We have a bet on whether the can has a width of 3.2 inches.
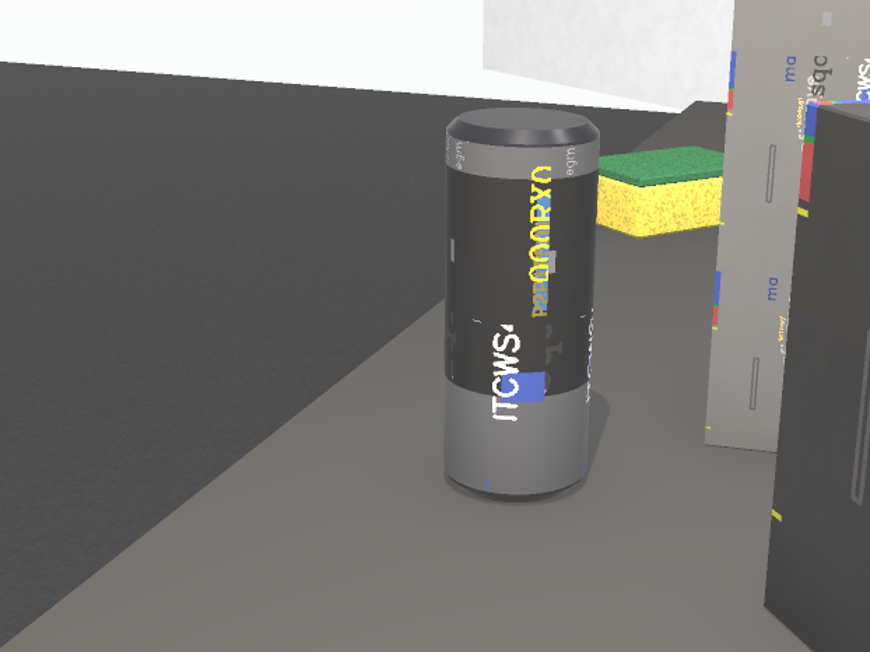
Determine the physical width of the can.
roughly 2 inches

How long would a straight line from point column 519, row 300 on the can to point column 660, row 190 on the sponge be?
16 inches or so.

